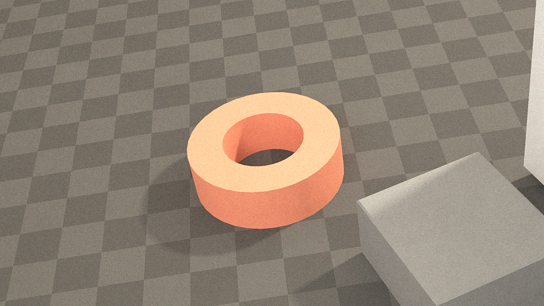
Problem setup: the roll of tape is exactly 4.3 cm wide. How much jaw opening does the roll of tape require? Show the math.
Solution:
True size = 4.3 cm (as stated)
So the width is 4.3 cm.
